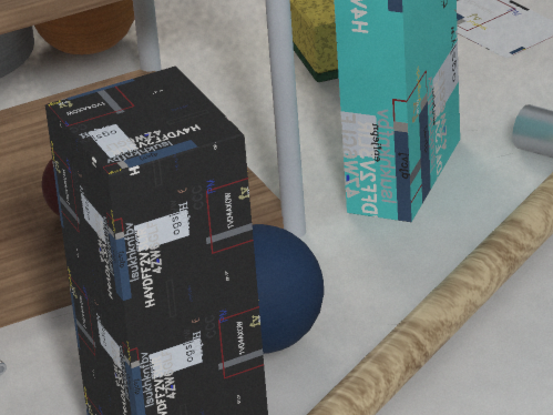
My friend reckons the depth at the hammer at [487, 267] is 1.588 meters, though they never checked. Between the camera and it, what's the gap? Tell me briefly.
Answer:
About 1.348 meters from the camera.
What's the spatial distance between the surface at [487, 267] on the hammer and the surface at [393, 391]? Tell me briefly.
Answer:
Somewhere around 0.106 meters.
